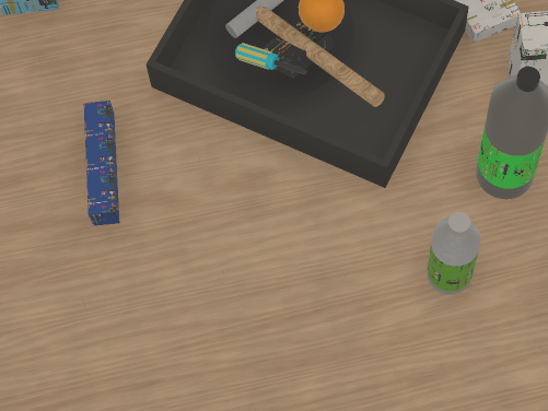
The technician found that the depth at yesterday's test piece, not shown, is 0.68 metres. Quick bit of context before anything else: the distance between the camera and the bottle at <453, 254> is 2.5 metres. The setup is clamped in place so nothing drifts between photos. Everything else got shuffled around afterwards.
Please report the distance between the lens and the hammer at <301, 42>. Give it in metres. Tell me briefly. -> Along the camera's viewing axis, the hammer at <301, 42> is 2.78 metres out.
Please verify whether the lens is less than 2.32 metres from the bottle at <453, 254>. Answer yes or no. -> no
